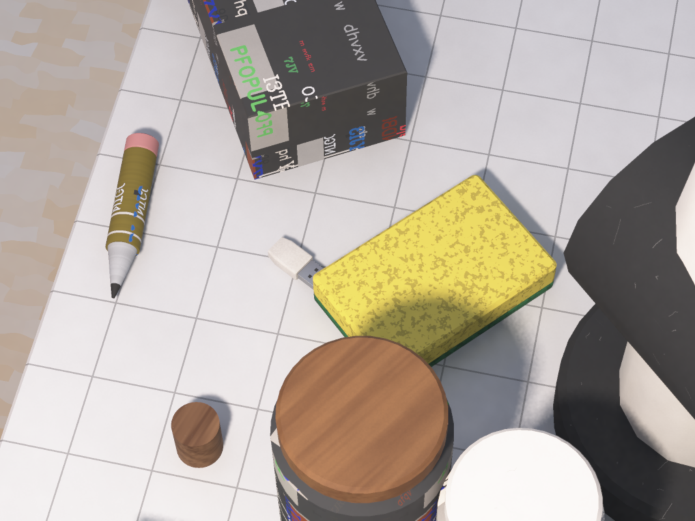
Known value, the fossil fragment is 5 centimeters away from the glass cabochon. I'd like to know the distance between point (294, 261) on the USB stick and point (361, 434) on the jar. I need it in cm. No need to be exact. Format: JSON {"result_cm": 22}
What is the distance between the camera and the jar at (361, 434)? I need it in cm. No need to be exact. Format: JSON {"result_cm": 77}
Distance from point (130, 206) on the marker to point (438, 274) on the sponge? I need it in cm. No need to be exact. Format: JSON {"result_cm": 17}
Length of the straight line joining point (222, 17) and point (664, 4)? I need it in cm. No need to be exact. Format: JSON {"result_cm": 27}
